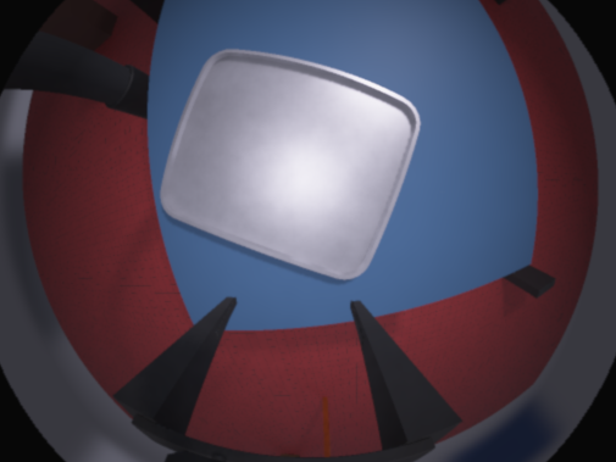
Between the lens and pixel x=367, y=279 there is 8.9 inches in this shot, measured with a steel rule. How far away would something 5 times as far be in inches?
That comes to 44.5 inches.
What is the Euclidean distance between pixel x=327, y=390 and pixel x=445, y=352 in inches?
In the real scene, pixel x=327, y=390 and pixel x=445, y=352 are separated by 29.7 inches, point to point.
